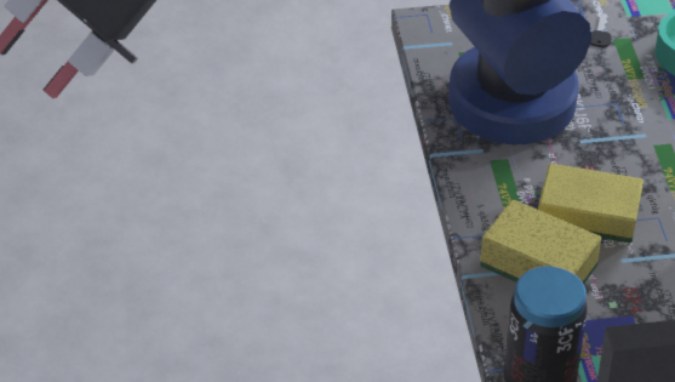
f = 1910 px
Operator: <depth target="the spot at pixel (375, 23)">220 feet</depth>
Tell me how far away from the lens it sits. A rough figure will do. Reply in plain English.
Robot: 220 feet can't be right. It looks like about 10 feet.
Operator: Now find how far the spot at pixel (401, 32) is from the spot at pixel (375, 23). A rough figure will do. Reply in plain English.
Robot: I'd say 4 feet.
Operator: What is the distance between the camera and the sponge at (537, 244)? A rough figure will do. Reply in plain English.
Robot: Close to 6 feet.
